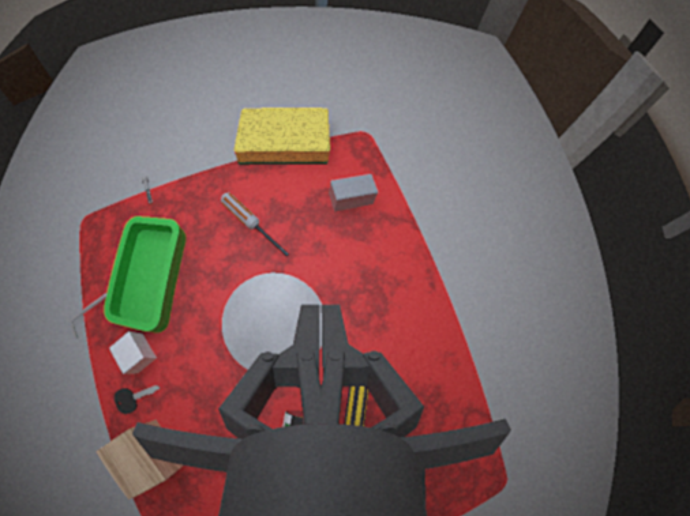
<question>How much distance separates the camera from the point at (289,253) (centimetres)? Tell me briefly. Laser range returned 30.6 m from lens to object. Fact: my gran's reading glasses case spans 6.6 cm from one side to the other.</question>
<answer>Roughly 30.6 cm. The 30.6 m figure must have the wrong number or unit.</answer>
